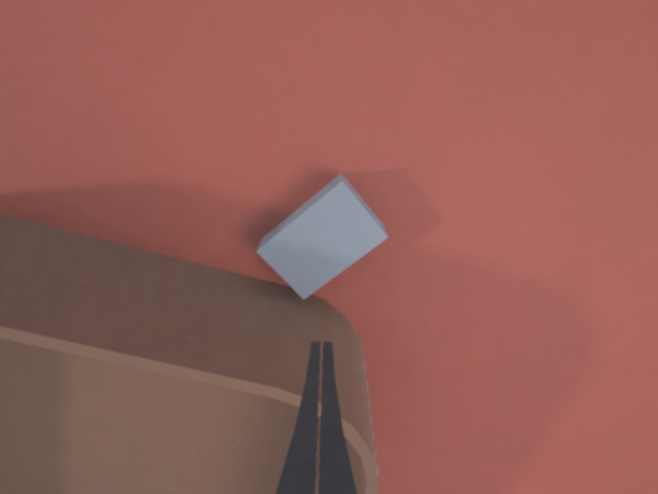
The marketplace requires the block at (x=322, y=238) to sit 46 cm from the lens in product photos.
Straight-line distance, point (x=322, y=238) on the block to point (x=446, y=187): 7 cm.
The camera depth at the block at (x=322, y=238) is 17 cm.
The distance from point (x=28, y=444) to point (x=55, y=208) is 18 cm.
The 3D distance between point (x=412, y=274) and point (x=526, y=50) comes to 11 cm.
